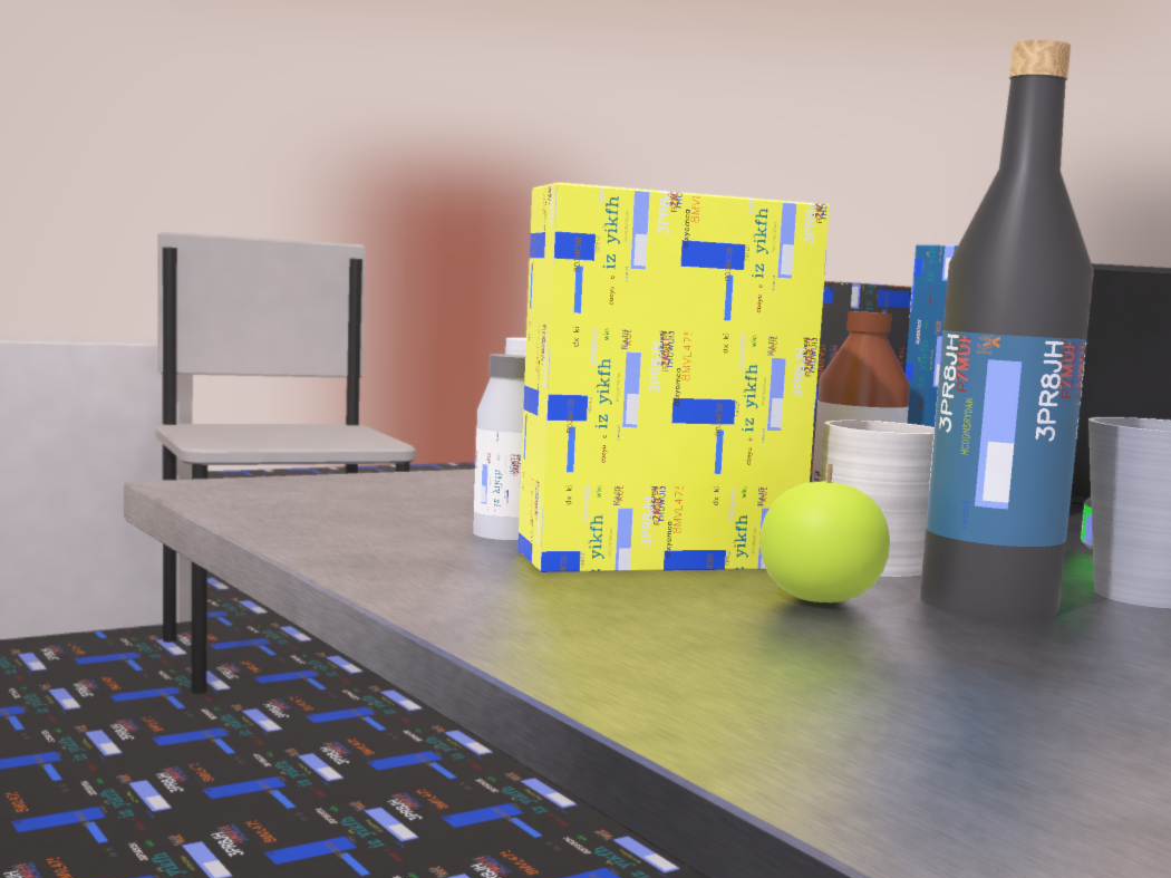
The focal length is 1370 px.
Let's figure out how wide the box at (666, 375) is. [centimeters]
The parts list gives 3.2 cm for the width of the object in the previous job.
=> Close to 17.2 centimeters.
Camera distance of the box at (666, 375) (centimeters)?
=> I'd estimate 78.8 centimeters.
